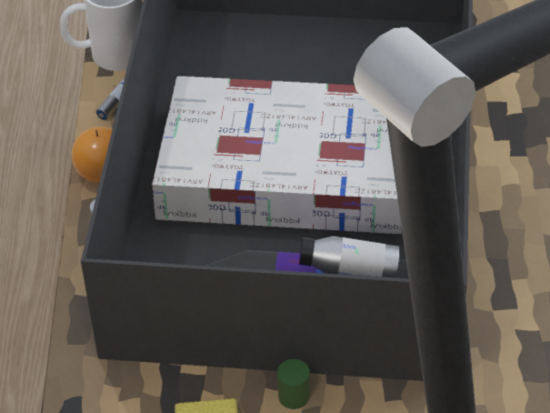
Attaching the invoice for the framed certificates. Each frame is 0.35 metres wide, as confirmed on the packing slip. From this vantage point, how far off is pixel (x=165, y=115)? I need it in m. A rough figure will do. Approximately 2 metres.
